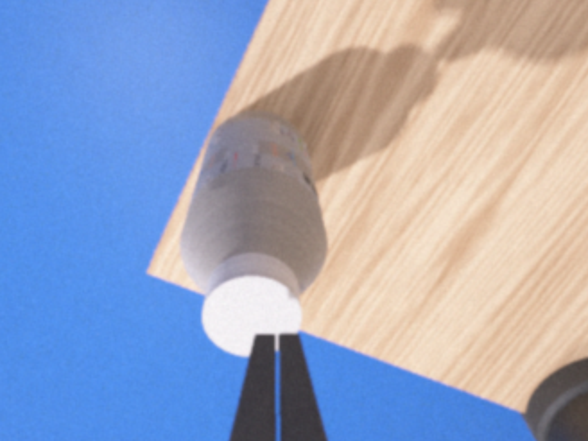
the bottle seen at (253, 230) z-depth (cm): 16.7
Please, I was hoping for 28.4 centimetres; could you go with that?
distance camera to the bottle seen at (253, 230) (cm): 16.7
